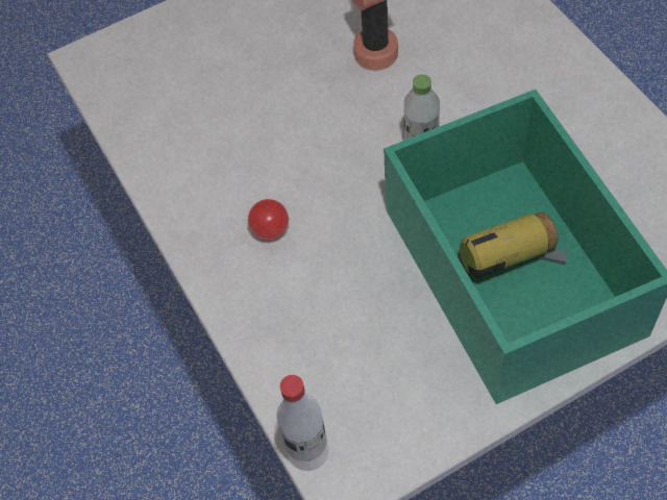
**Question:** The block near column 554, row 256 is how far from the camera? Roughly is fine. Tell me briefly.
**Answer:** 1.6 metres or so.

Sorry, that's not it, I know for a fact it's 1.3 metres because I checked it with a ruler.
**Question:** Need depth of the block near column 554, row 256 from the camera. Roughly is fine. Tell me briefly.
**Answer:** Depth: 1.3 metres.

